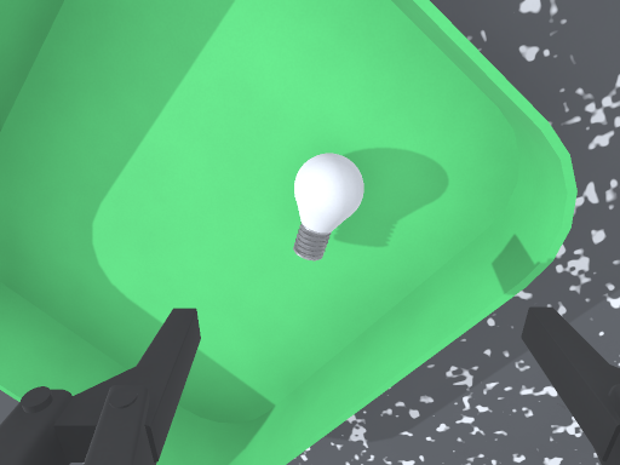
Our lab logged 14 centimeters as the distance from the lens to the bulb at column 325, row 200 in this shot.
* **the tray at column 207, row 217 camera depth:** 17.5 centimeters.
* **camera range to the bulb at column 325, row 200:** 14 centimeters.
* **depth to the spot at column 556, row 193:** 12.1 centimeters.
